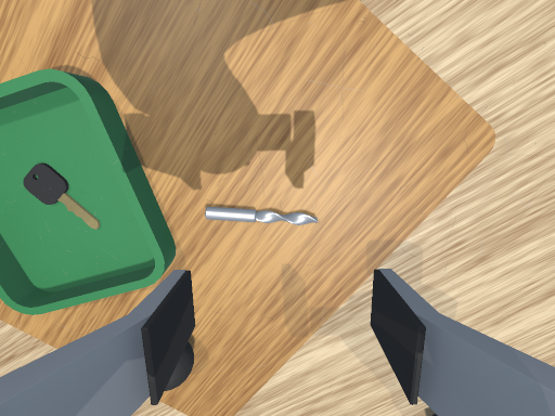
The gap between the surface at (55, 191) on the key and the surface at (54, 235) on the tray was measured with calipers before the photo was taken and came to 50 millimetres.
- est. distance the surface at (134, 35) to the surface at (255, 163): 144 millimetres
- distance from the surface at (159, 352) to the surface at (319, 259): 213 millimetres
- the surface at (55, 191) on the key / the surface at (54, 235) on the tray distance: 50 millimetres
